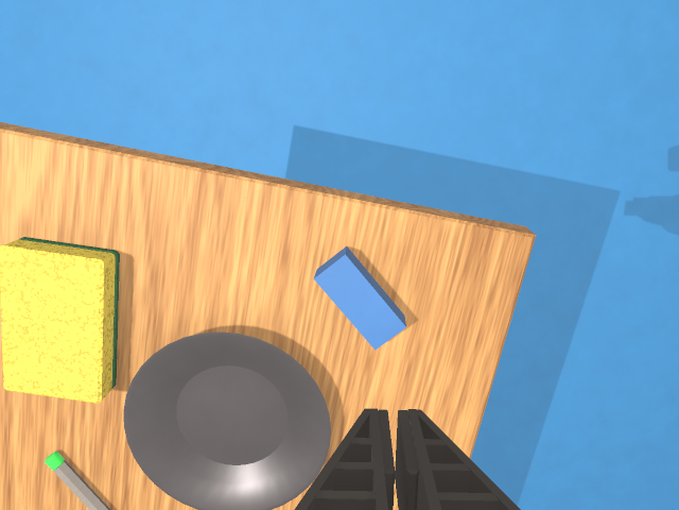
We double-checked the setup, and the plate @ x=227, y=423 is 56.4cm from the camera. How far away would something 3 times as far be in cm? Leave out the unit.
169.2
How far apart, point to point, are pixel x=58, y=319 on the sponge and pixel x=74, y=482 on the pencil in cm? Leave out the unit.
19.5
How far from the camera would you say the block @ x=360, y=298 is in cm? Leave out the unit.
49.5
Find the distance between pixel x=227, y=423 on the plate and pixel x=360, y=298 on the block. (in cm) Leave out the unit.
19.8
